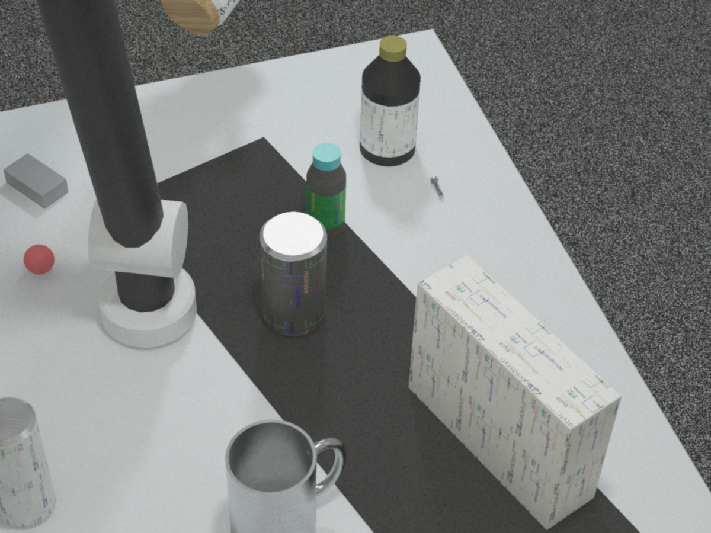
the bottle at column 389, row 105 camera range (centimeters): 152
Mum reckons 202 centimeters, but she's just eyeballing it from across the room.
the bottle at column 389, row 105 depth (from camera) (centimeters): 152
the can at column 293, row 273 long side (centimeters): 13
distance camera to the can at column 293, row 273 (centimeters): 134
